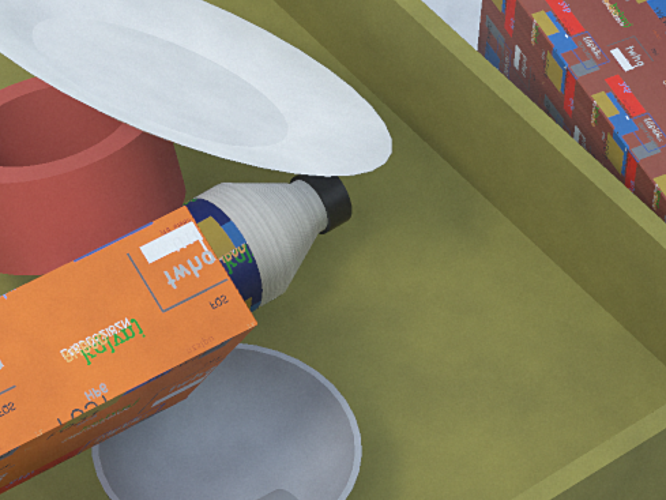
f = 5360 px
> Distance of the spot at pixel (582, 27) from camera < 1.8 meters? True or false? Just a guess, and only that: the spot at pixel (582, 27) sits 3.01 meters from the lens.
False
